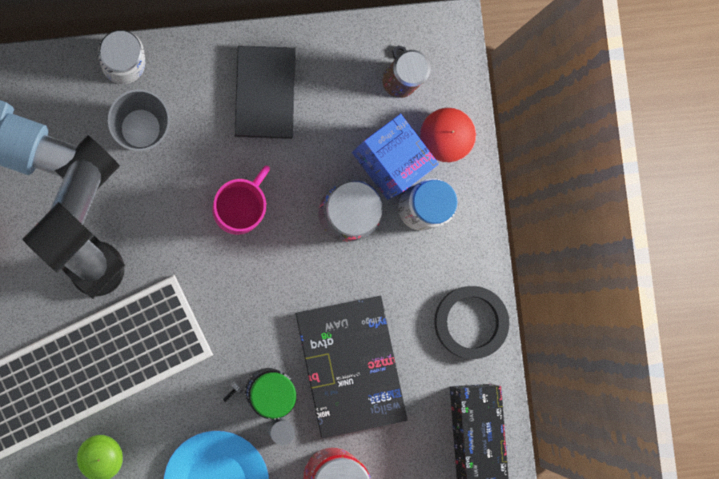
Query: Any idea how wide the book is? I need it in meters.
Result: 0.13m.
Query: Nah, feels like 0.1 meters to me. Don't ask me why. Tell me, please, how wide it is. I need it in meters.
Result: 0.13m.
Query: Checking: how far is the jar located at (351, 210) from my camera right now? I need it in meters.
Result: 2.31m.
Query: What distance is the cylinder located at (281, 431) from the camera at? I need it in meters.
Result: 2.32m.
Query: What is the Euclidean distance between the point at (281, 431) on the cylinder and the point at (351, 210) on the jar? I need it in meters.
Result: 0.33m.
